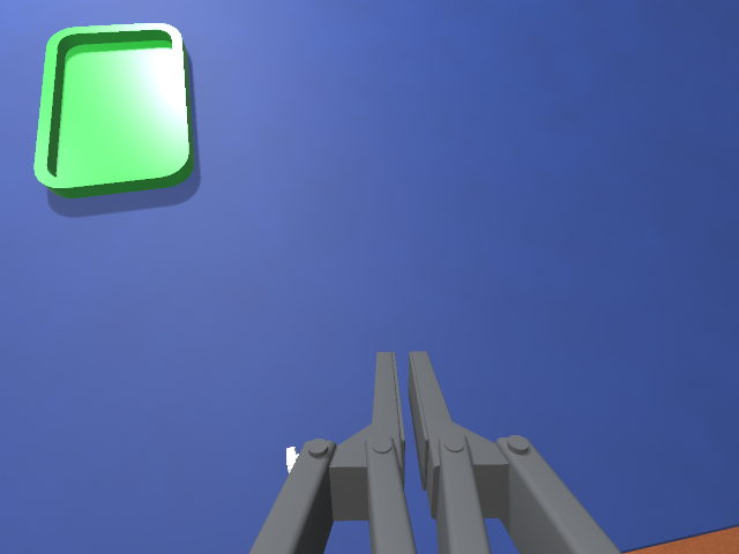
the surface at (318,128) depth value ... 31 cm
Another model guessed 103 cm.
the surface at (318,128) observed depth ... 31 cm
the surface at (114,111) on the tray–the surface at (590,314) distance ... 39 cm
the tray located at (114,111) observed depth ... 30 cm
